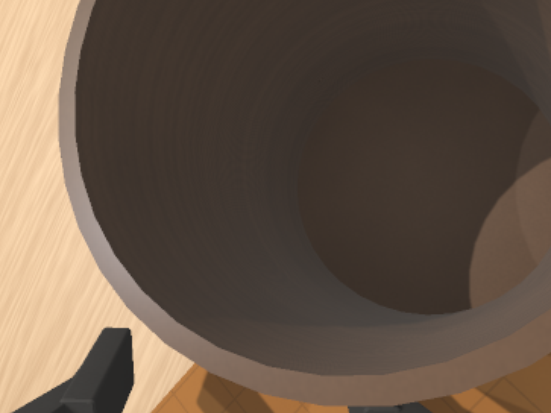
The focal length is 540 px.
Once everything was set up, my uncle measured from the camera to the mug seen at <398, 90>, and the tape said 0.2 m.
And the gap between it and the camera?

0.2 m

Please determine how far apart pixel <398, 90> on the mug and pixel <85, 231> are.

0.142 m

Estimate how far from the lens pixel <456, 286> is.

0.186 m

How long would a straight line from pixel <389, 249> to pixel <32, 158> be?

0.187 m

